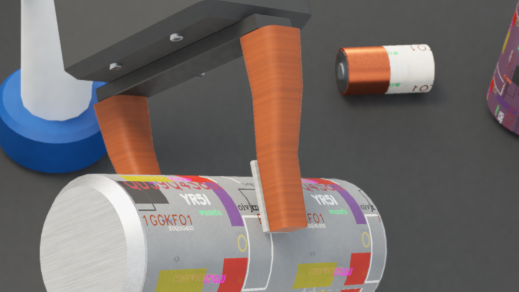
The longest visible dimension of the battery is 6.7 cm.
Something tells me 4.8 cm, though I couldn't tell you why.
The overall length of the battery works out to 6.7 cm.
